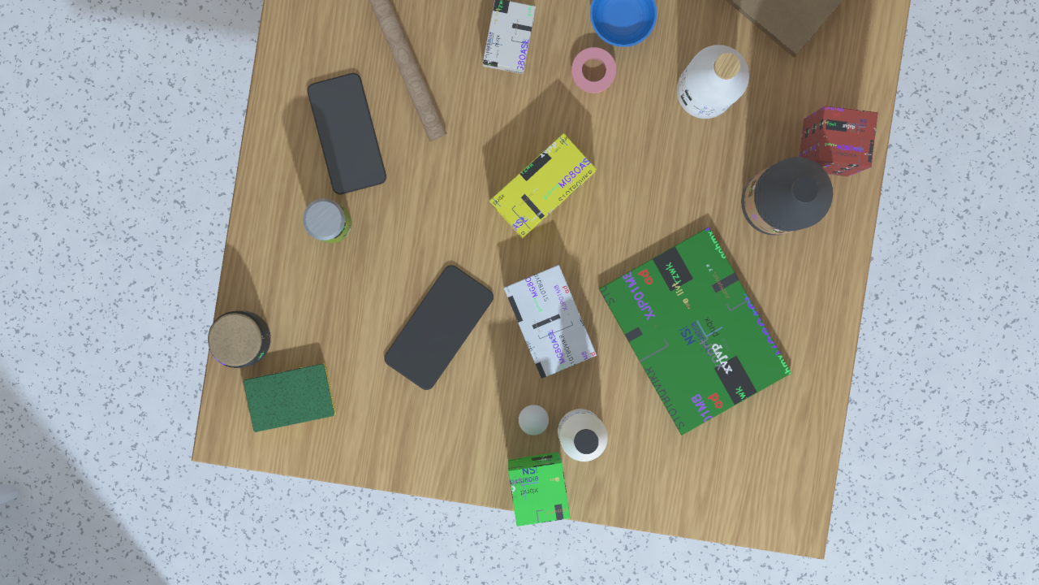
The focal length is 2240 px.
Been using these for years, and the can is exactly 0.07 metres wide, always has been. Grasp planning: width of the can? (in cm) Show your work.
Physical size ~ 7.0 cm, as given
There's nothing to calculate: the width is 7.0 cm.
